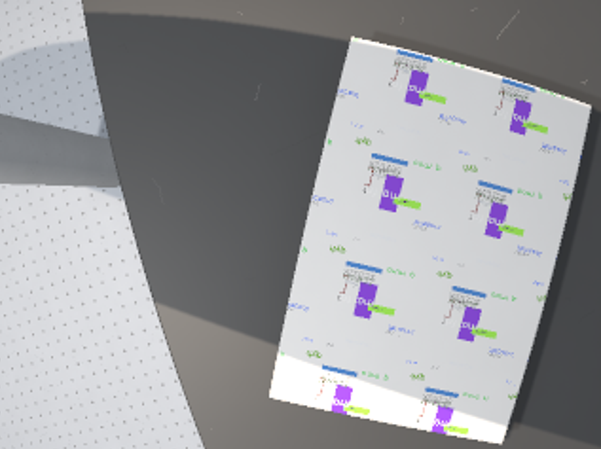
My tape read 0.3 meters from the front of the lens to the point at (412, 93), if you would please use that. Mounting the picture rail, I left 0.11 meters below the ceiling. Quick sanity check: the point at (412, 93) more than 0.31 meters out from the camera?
No.
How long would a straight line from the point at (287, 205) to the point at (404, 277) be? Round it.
0.08 meters.
